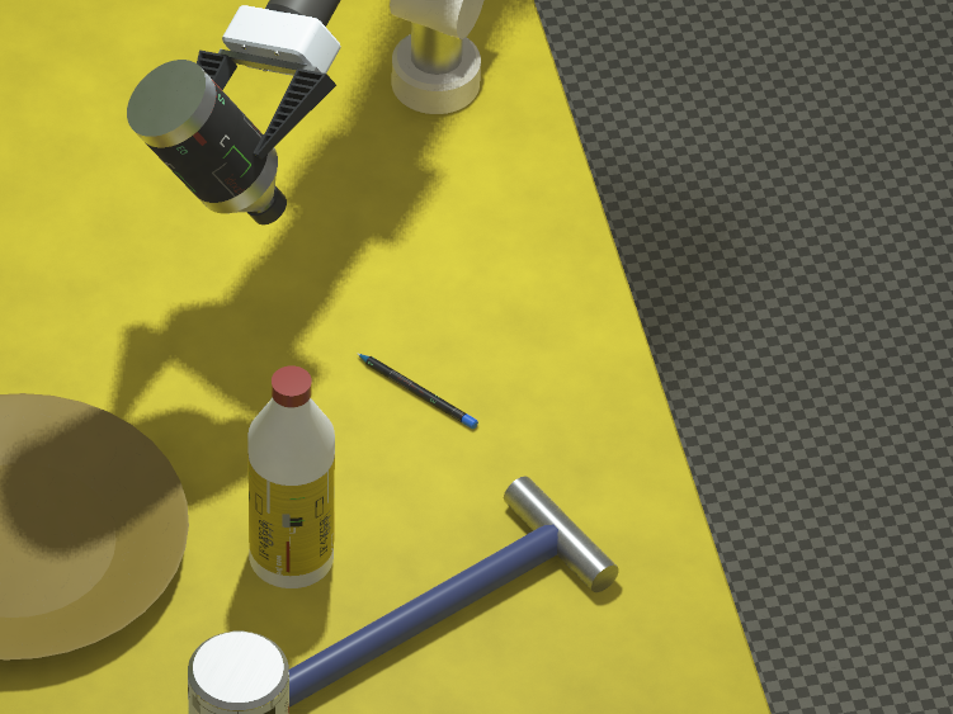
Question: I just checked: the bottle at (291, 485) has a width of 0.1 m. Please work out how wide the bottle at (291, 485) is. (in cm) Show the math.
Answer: Real size = 10.0 cm (your figure)
So the width is 10.0 cm.
